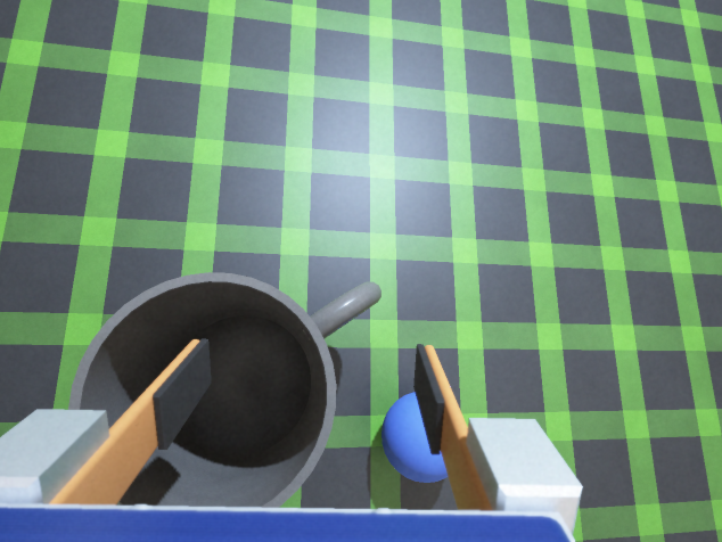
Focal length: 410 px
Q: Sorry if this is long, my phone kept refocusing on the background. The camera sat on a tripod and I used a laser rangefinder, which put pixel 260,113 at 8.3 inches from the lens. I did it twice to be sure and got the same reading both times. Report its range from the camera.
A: 8.3 inches
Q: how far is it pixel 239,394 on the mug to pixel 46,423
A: approx. 4.6 inches
